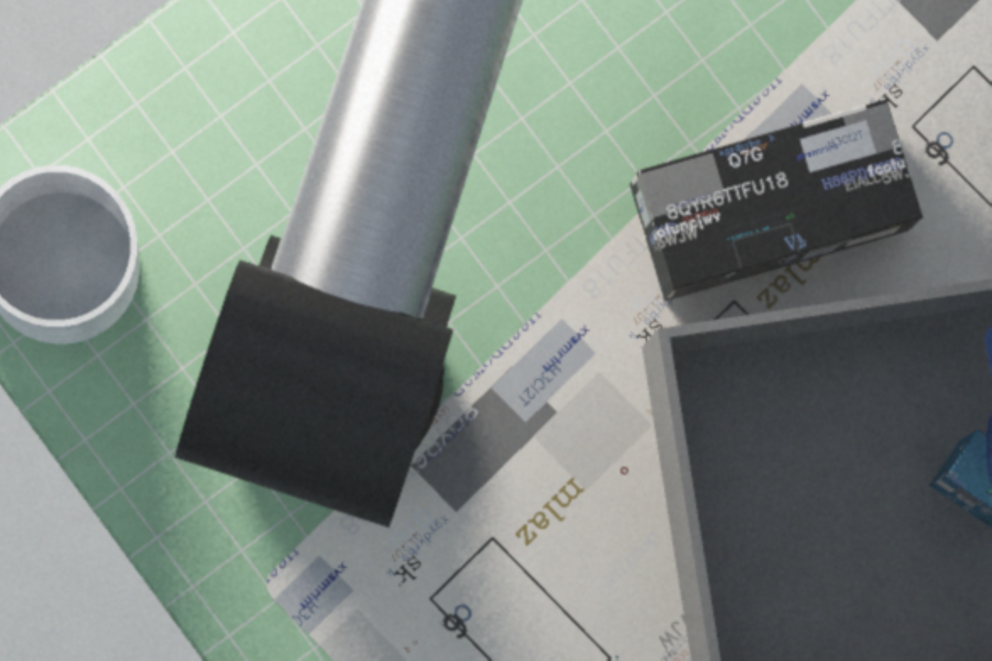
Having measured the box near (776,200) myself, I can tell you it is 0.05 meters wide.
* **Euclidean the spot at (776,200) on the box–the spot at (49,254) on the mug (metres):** 0.28
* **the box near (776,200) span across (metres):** 0.05
